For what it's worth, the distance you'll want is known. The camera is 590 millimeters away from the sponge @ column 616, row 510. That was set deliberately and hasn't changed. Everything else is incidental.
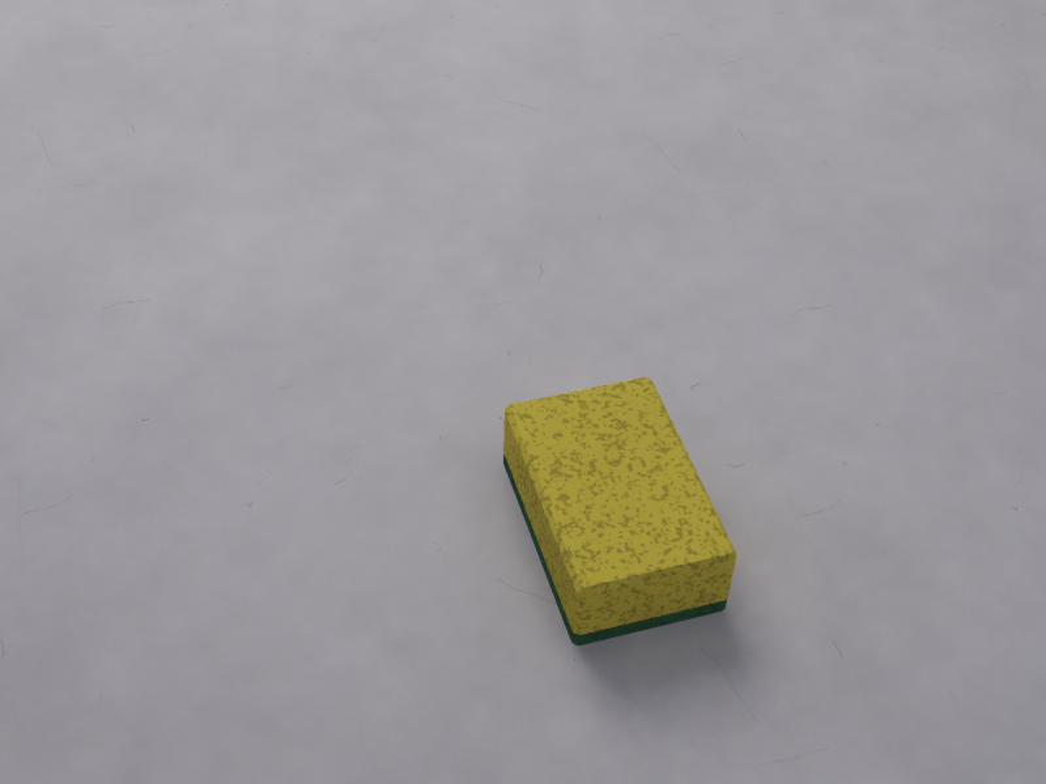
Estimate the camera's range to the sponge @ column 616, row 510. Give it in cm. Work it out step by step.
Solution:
Depth ≈ 59.0 cm, as given
There's nothing to calculate: the depth is 59.0 cm.
